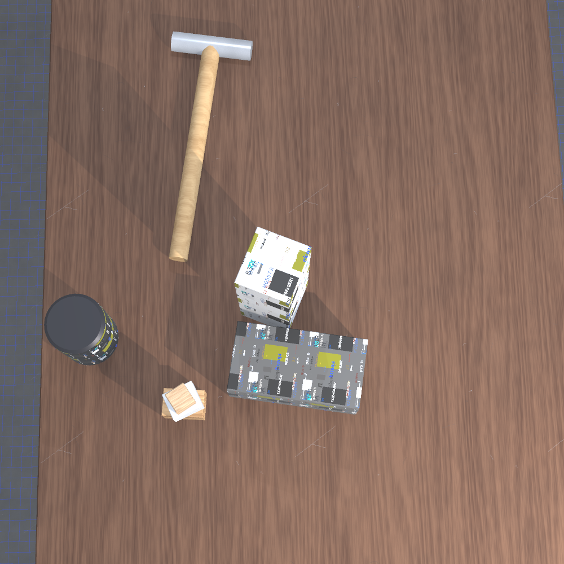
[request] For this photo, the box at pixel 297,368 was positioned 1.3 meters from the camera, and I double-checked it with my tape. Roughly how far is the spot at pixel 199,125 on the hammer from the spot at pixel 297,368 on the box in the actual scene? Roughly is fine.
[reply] The Euclidean distance from the spot at pixel 199,125 on the hammer to the spot at pixel 297,368 on the box measures 0.4 meters.
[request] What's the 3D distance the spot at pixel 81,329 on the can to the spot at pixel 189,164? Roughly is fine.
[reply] Straight-line distance, the spot at pixel 81,329 on the can to the spot at pixel 189,164: 0.3 meters.
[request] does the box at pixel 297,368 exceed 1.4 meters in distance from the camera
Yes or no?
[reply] no
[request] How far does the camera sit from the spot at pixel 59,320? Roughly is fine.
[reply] The range from the camera to the spot at pixel 59,320 is 1.3 meters.
